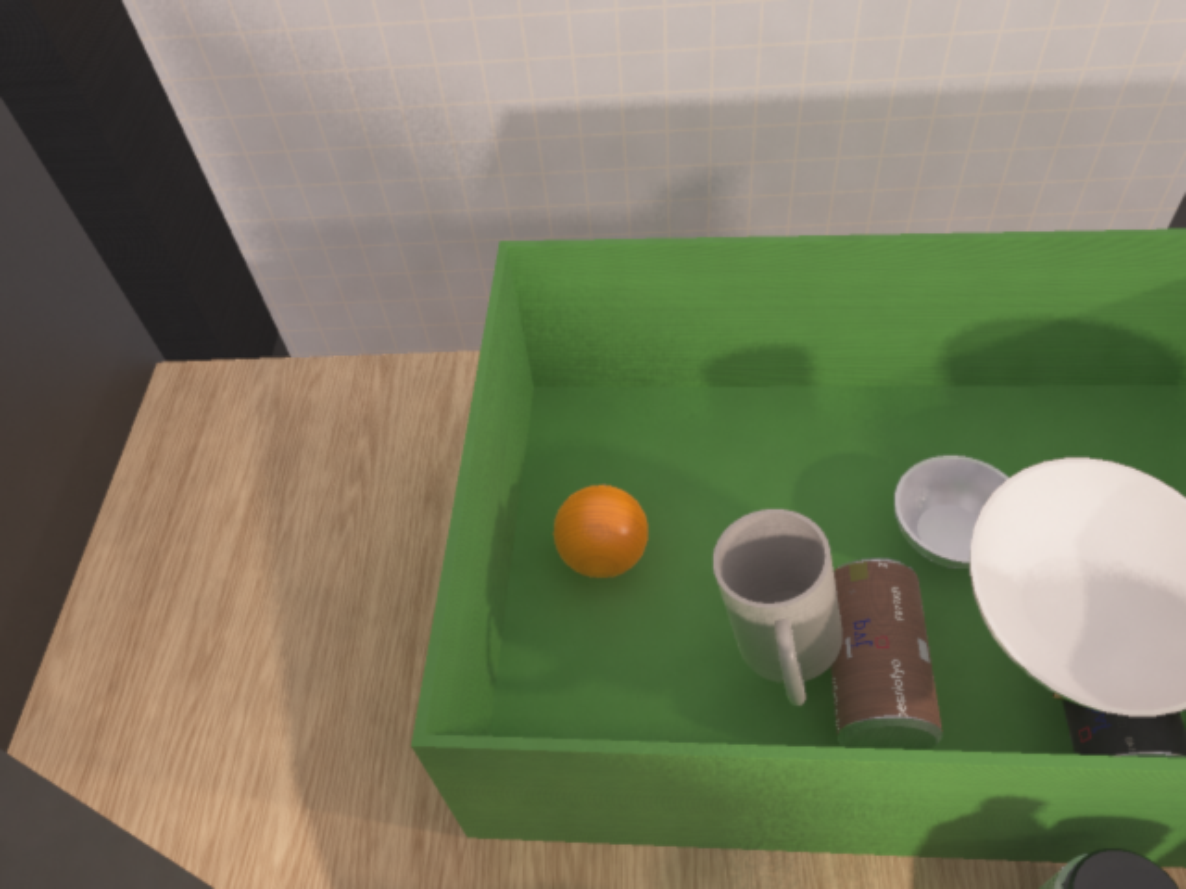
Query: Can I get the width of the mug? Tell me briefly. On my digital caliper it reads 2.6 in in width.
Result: Using the given value, 2.6 in.
